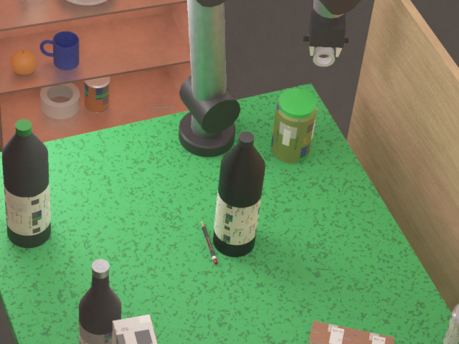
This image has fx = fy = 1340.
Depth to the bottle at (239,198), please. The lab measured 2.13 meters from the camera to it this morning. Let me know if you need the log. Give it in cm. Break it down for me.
Depth ~ 213.0 cm, as given
So the depth is 213.0 cm.
